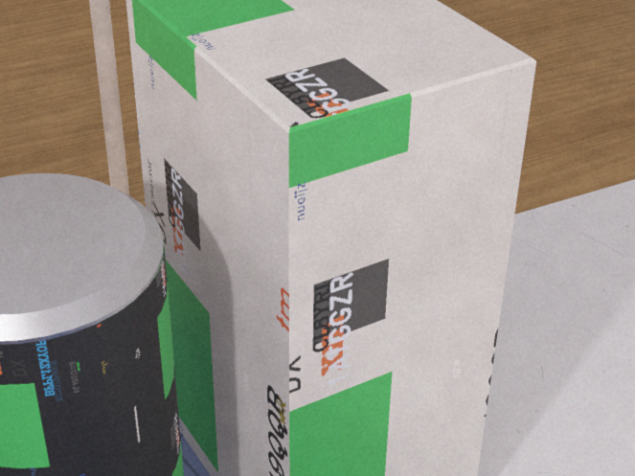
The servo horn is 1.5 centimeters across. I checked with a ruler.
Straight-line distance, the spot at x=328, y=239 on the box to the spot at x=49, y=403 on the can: 7.4 centimeters.
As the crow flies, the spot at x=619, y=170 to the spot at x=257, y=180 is 171.8 centimeters.
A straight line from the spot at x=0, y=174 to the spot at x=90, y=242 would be 168.2 centimeters long.
